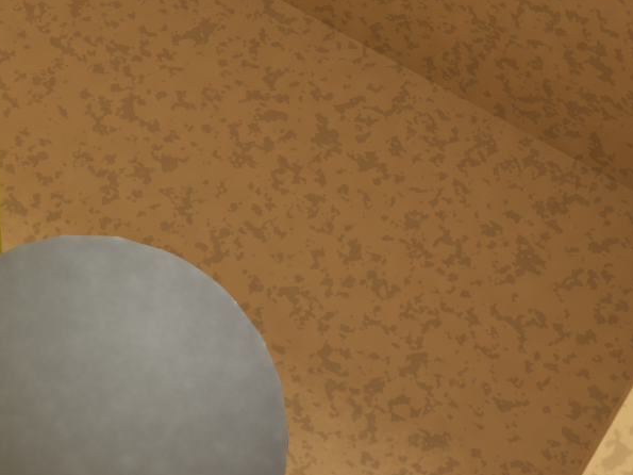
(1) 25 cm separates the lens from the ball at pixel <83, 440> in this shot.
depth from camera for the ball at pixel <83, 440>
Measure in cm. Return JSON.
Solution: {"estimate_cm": 25}
